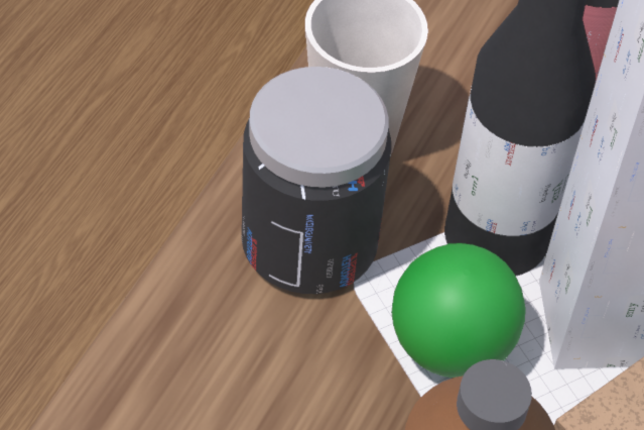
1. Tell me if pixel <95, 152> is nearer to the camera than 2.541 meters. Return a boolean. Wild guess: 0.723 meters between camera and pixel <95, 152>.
True
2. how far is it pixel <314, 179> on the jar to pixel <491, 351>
approx 0.124 meters
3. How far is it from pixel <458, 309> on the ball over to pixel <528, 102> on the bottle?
The distance is about 0.108 meters.
